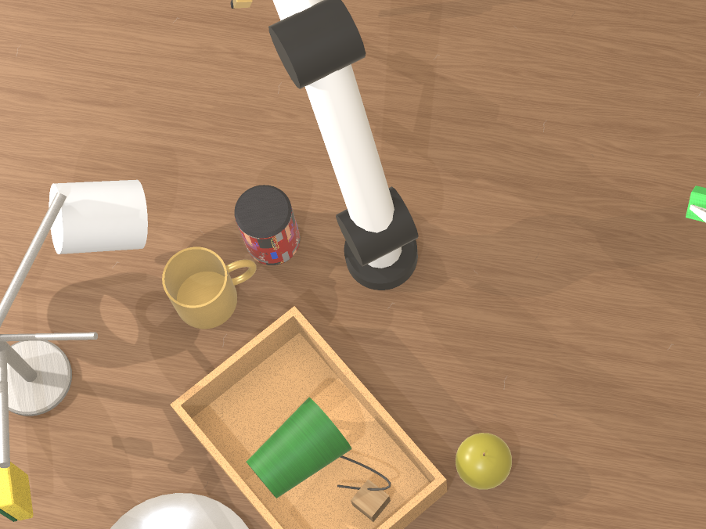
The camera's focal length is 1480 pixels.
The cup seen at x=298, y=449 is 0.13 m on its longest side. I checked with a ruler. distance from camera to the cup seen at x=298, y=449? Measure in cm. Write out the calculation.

Actual size ≈ 13.0 cm (as stated)
Endpoints: (261, 480), (331, 422)
Size in pixels = √((331 − 261)² + (480 − 422)²) = 91 px
Depth = focal length × actual size / size in pixels = 1480 × 13.0 / 91 = 211.4 cm
